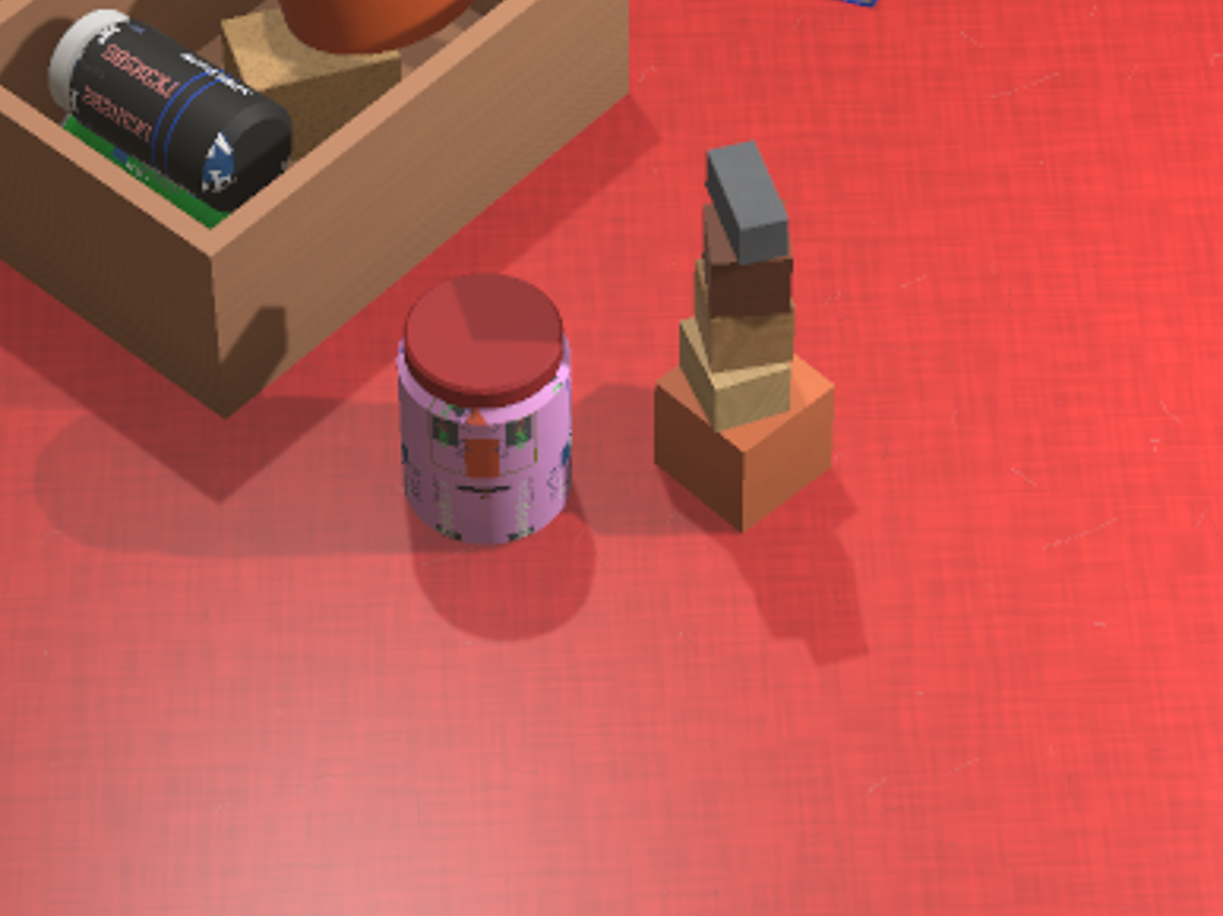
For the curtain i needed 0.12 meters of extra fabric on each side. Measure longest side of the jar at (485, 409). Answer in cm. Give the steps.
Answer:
Distance from the camera ≈ 232.5 cm
Edge pixels: (485, 273), (485, 541)
Size in pixels = 541 - 273 = 268 px
Focal length ≈ 4890 px
True size = distance from the camera * size in pixels / focal length = 232.5 * 268 / 4890 = 12.7 cm
